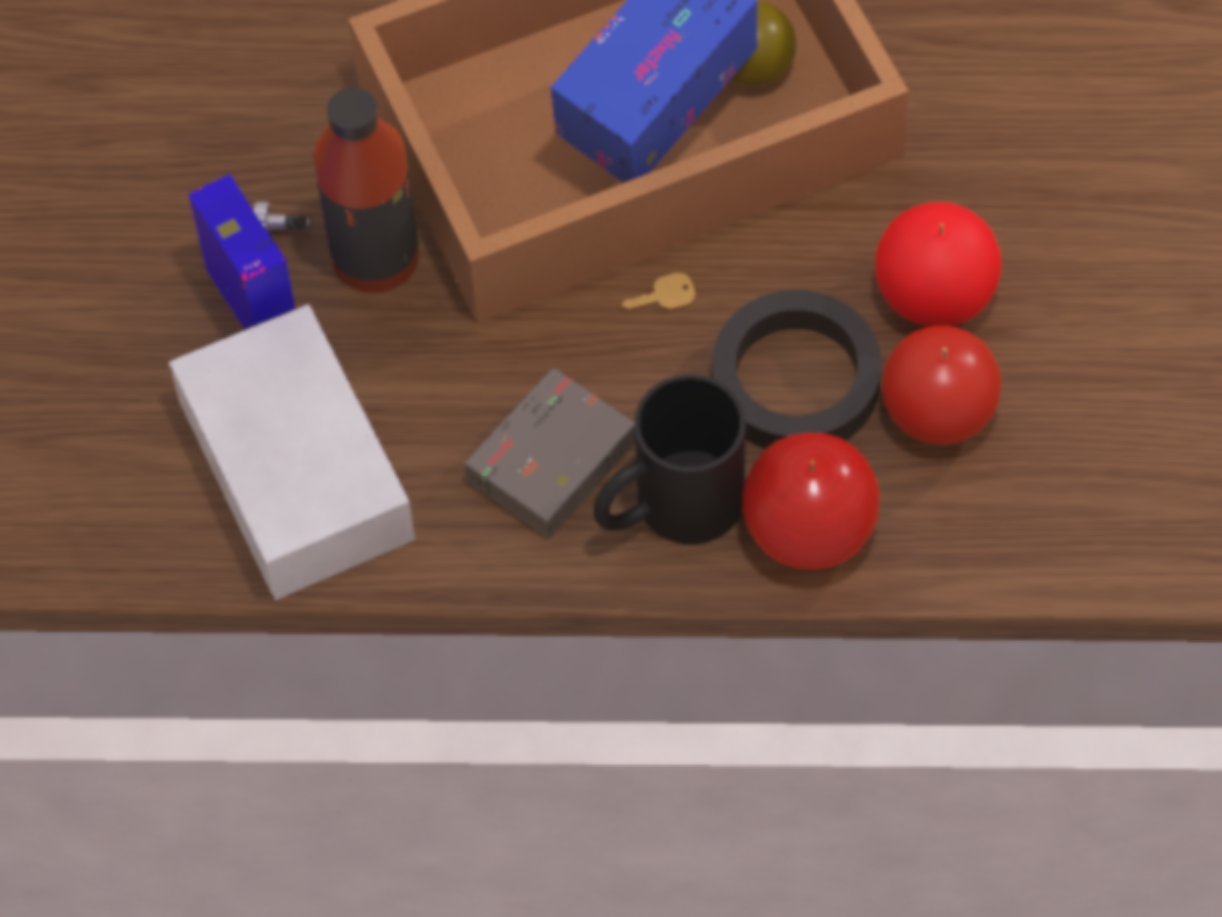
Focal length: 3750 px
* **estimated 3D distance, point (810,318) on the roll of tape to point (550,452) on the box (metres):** 0.19
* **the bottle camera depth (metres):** 2.28
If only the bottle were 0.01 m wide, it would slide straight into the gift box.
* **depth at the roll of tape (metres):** 2.35
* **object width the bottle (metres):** 0.06
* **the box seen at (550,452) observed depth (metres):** 2.29
